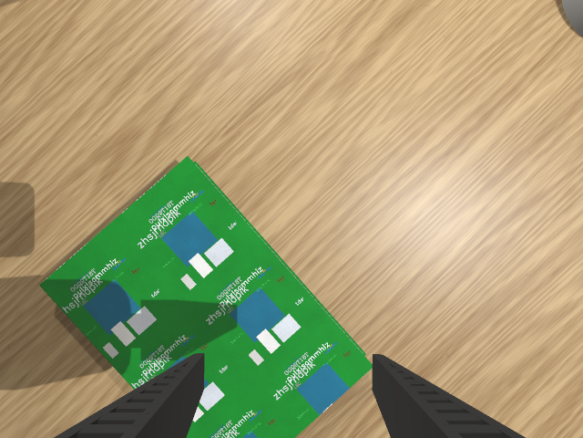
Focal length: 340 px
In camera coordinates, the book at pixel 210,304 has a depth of 23.6 cm.
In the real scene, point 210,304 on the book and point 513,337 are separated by 23.4 cm, point to point.
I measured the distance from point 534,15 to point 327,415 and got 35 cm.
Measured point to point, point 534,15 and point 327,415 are 35 cm apart.
